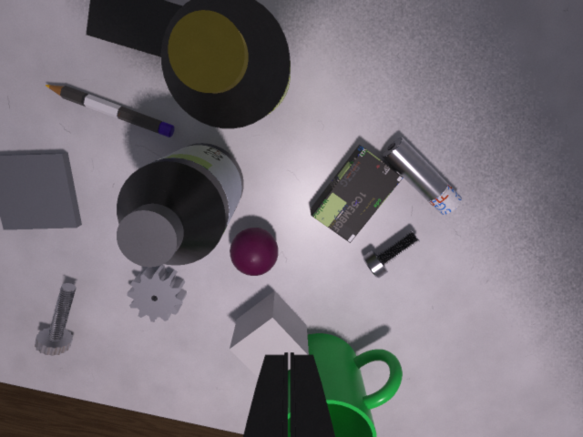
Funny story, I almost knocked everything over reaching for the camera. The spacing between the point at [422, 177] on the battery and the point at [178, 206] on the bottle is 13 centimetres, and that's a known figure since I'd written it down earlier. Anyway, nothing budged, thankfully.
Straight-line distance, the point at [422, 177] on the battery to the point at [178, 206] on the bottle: 13 centimetres.
